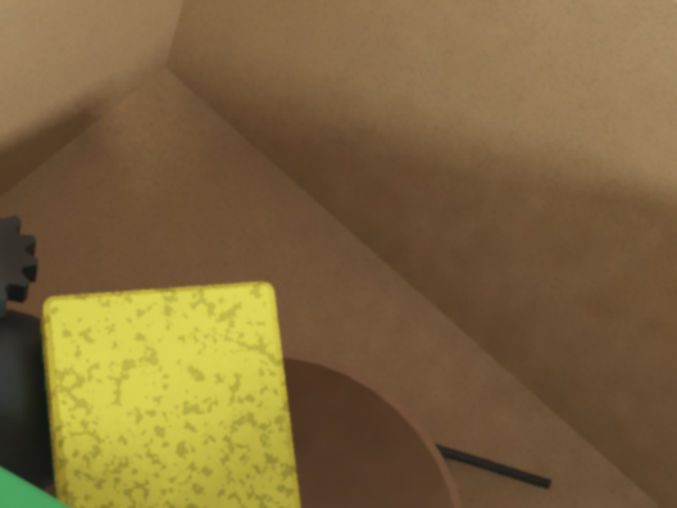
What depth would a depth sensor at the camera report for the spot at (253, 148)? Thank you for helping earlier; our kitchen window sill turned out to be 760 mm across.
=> 834 mm
